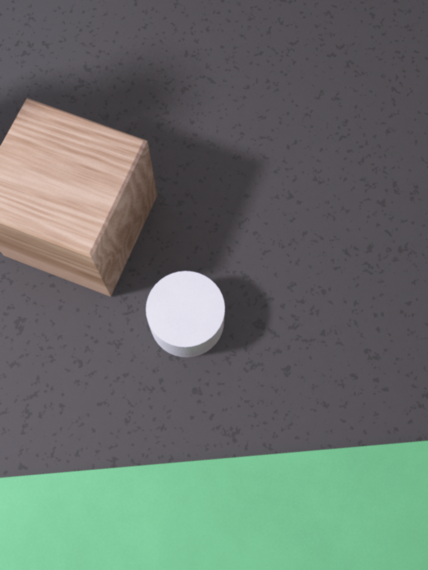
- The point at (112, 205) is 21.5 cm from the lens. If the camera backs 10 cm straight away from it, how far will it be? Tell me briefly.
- That would be 31.5 cm.
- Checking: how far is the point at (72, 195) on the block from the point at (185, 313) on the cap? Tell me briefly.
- Straight line: 5.4 cm.
